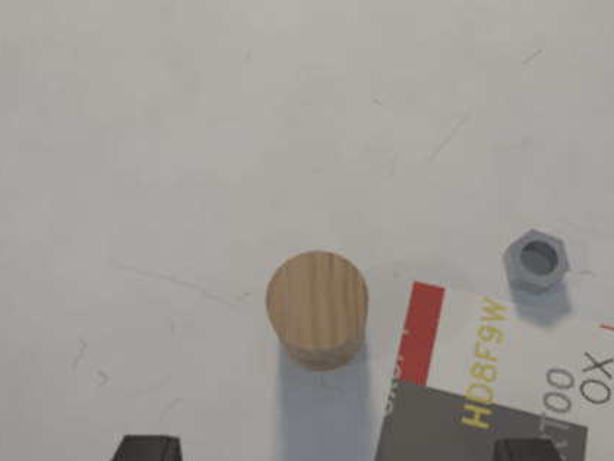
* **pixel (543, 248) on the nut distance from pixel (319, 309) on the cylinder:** 8.9 cm
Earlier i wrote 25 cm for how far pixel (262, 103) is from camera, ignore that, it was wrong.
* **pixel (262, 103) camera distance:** 25.6 cm
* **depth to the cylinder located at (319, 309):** 18.5 cm
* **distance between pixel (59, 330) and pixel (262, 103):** 11.6 cm
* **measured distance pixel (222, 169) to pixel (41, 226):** 7.1 cm
